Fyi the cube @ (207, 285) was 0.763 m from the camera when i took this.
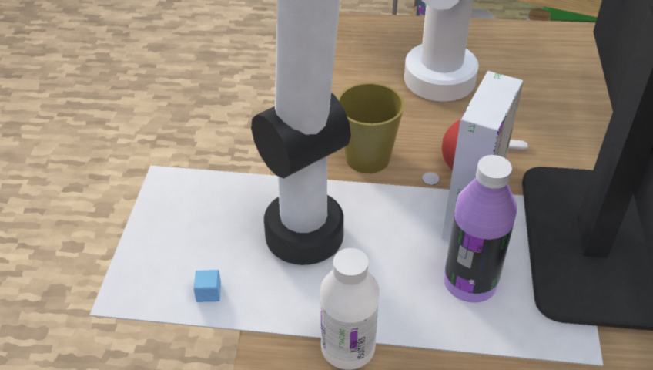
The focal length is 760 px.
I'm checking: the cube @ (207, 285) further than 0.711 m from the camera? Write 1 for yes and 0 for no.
1
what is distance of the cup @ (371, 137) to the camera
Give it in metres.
Roughly 0.861 m
